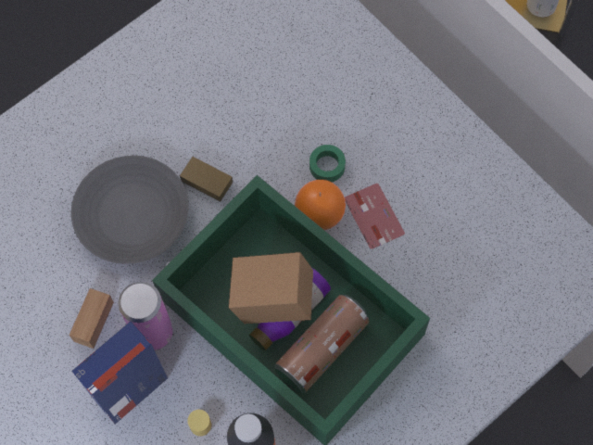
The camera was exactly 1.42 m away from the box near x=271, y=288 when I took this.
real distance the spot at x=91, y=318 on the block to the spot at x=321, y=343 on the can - 0.31 m.
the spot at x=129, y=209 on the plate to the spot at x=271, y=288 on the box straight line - 0.27 m.
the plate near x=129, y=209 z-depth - 1.58 m.
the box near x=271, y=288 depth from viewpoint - 1.42 m.
